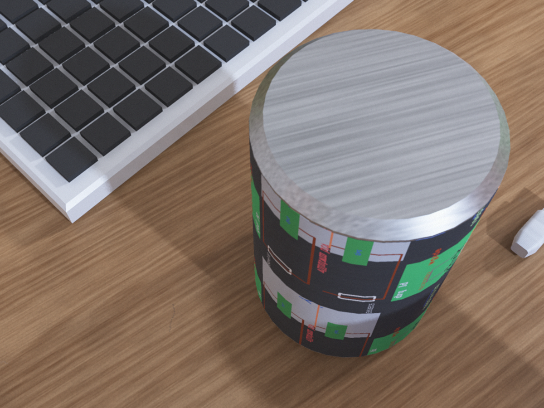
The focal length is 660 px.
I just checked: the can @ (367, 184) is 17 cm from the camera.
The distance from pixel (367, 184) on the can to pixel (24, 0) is 24 cm.
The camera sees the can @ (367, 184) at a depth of 17 cm.
